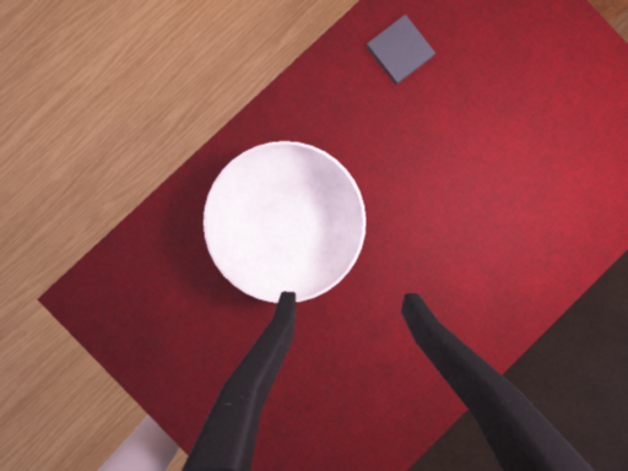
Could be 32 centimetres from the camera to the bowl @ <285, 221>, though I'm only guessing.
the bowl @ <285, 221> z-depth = 34.8 centimetres.
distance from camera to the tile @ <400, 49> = 35.2 centimetres.
